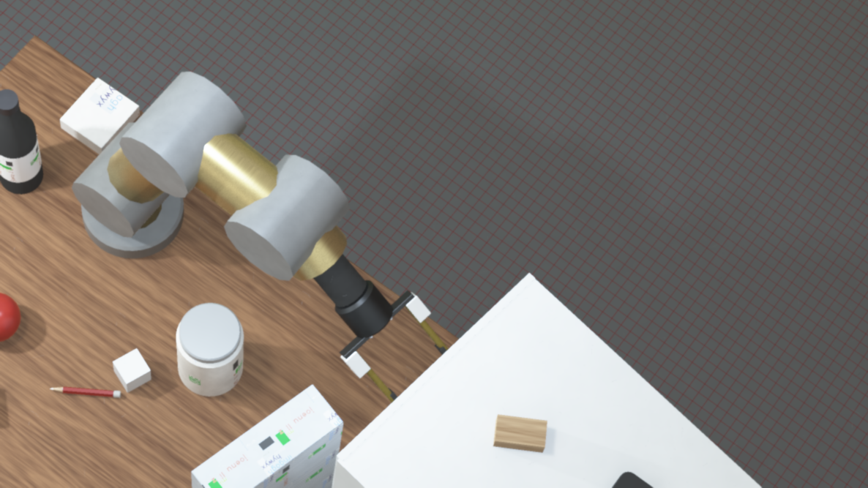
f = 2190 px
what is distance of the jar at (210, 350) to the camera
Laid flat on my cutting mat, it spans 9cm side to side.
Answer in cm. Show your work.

Actual span ≈ 9.0 cm (given)
Endpoints: (177, 349), (243, 349)
Span in the image = 243 - 177 = 66 px
Depth = focal length × actual span / span in the image = 2190 × 9.0 / 66 = 298.6 cm
